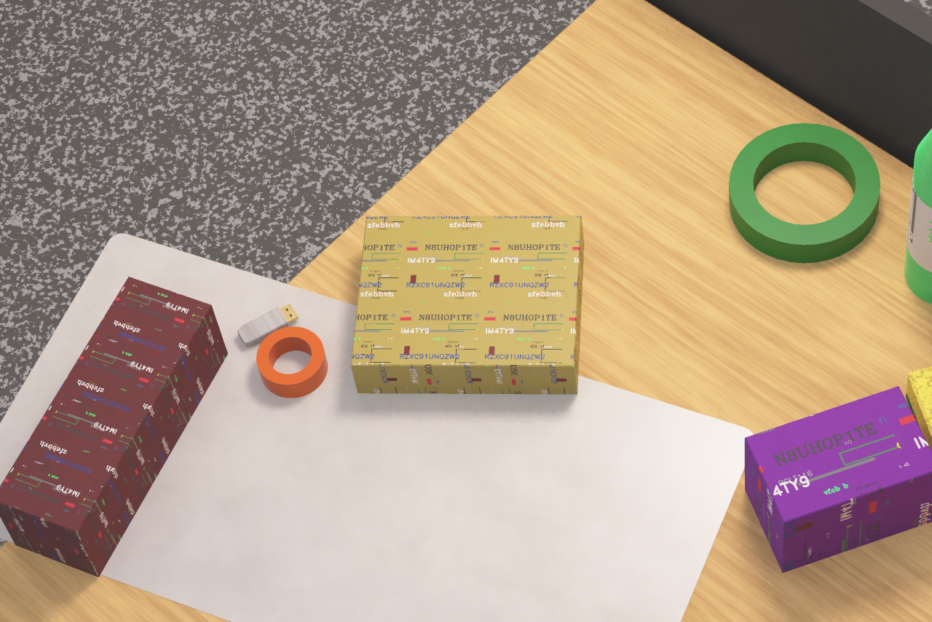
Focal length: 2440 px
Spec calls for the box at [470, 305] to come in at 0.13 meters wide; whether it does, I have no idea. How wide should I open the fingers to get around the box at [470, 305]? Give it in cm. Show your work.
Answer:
Depth ≈ 177.0 cm
Edges: (357, 304), (581, 305)
Size in pixels = sqrt((581 - 357)^2 + (305 - 304)^2) = 224 px
Physical size = depth * size in pixels / focal length = 177.0 * 224 / 2440 = 16.2 cm
